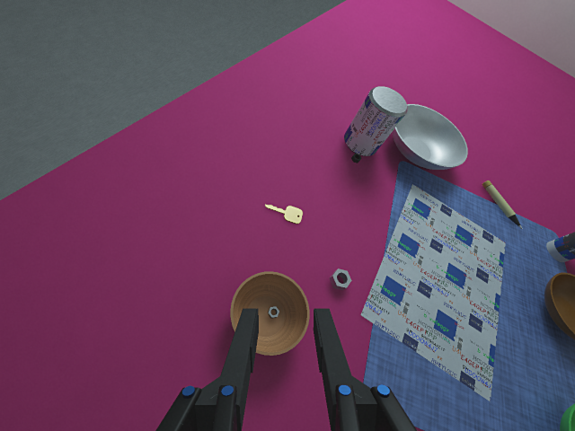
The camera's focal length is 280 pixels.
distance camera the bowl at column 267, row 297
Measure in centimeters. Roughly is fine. 37
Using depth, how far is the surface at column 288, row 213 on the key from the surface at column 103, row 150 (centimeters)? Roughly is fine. 29
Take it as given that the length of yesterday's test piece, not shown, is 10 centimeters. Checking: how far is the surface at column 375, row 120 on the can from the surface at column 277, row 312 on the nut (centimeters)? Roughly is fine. 36
